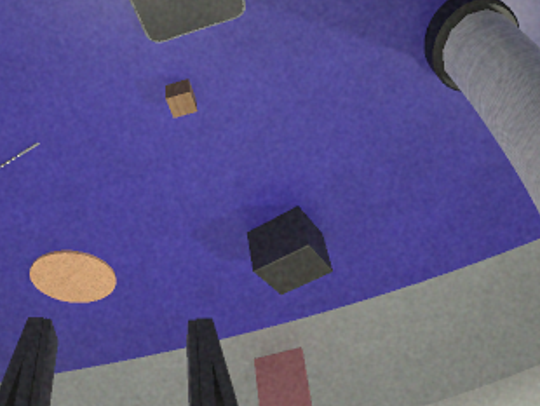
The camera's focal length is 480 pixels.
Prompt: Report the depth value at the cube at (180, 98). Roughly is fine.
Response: Looks like 36 cm.

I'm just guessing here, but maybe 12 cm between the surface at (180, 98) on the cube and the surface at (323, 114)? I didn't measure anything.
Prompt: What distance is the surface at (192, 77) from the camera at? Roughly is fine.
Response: Estimated at 37 cm.

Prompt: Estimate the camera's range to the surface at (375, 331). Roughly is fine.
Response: It's about 269 cm away.

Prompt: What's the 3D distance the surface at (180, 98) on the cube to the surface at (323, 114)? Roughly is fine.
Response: My estimate is 13 cm.

